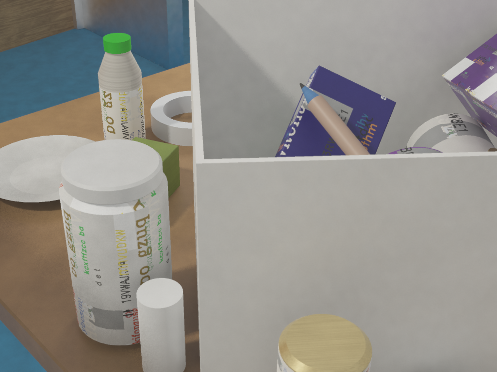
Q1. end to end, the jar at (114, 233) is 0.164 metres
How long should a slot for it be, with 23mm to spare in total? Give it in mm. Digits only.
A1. 187

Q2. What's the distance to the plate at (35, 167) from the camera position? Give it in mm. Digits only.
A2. 818

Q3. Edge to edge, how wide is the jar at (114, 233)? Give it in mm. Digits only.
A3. 78

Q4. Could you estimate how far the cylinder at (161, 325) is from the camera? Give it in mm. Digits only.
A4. 529

